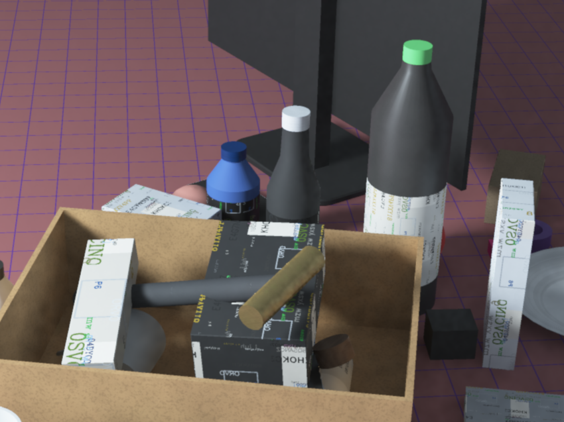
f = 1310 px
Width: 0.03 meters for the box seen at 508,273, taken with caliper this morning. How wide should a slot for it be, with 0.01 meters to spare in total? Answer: 0.04 meters
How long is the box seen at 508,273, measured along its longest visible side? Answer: About 0.16 meters
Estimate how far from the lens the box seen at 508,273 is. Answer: About 1.05 meters
